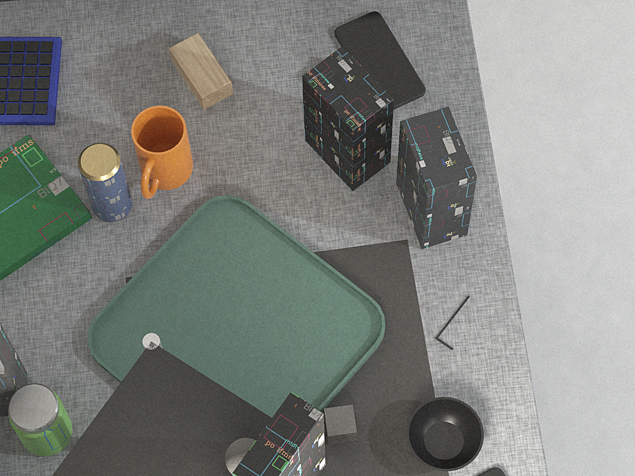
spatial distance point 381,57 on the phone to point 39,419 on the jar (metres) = 0.68
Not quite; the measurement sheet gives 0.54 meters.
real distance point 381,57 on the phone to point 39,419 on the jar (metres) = 0.54
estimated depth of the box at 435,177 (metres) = 1.59
